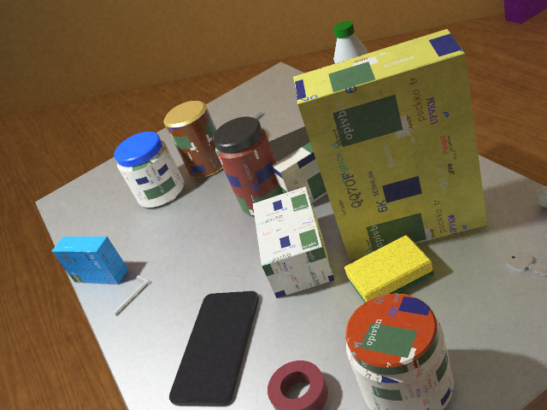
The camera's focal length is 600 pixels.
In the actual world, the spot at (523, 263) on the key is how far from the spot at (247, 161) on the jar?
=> Approx. 368mm
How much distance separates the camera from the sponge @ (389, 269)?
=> Approx. 695mm
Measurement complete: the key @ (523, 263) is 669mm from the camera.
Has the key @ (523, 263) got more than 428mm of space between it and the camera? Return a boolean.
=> True
